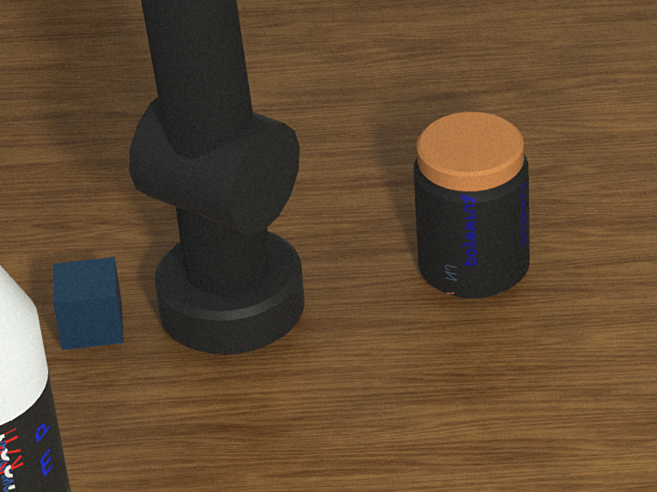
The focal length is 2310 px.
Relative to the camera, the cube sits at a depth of 1.4 m.
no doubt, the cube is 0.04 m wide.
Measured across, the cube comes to 0.04 m.
